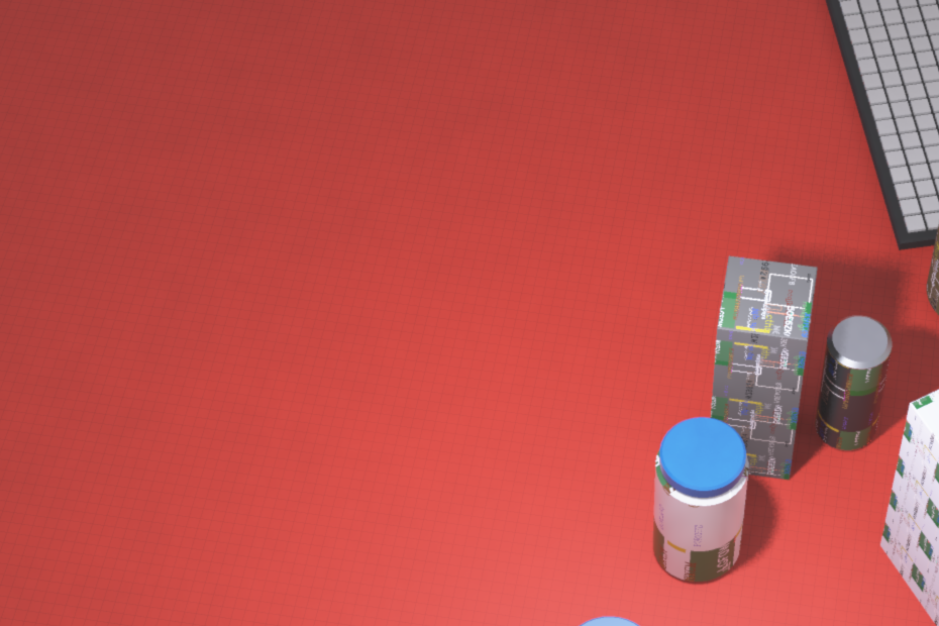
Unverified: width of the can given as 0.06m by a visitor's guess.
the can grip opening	0.05m
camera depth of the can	1.87m
